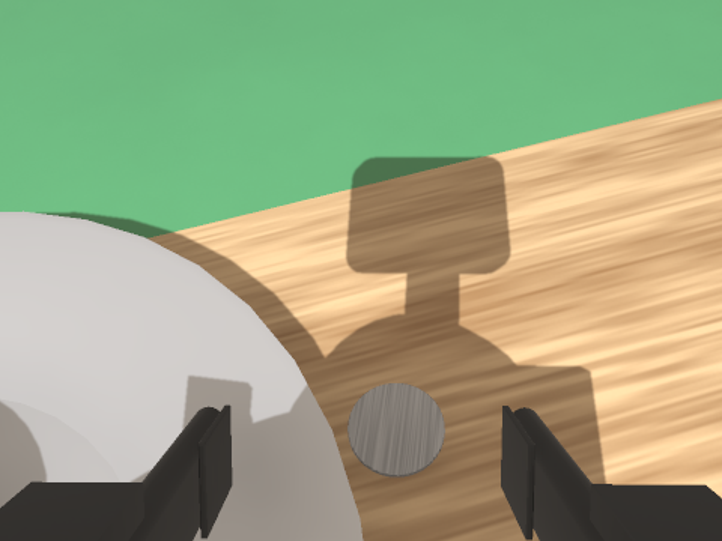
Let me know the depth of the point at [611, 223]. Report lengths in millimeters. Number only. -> 207
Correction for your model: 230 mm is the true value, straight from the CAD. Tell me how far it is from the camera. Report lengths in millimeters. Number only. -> 230
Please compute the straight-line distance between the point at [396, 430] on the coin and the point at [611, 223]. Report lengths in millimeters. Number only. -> 108
